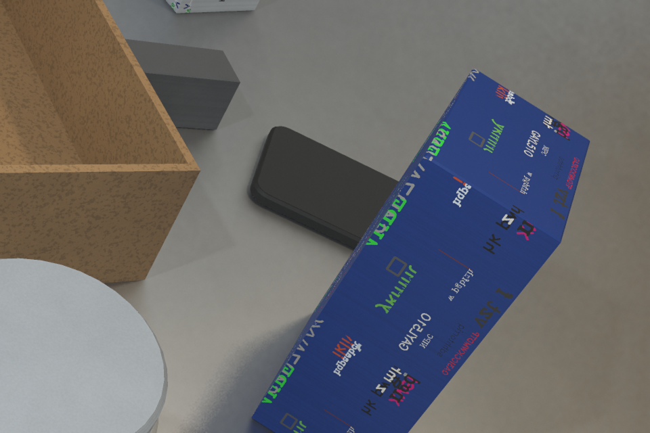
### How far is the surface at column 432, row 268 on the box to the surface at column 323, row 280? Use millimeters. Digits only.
176

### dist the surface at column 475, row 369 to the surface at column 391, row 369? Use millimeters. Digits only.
152

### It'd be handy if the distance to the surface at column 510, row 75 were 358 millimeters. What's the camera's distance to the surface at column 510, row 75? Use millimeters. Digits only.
918

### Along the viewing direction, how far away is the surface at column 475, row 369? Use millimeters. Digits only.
627

